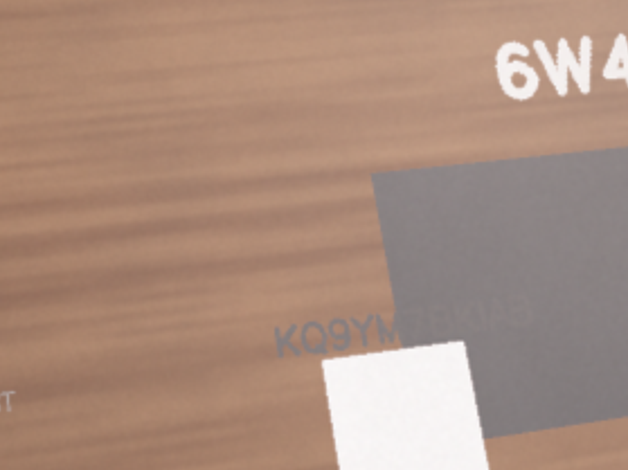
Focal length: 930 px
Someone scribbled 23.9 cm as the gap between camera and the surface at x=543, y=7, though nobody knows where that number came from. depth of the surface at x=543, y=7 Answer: 26.4 cm
